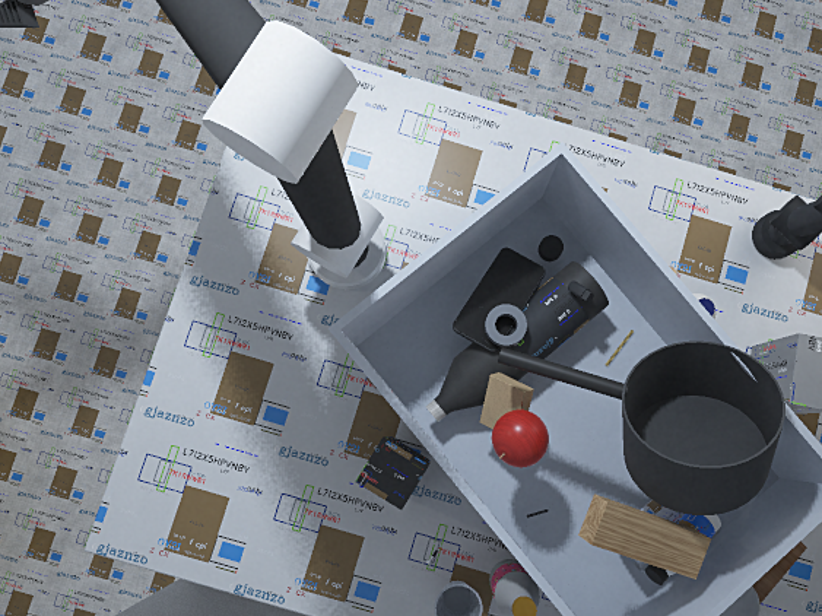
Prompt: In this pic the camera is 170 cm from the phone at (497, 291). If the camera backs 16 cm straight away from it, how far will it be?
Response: 186 cm

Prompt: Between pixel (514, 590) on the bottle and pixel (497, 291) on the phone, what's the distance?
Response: 57.3 cm

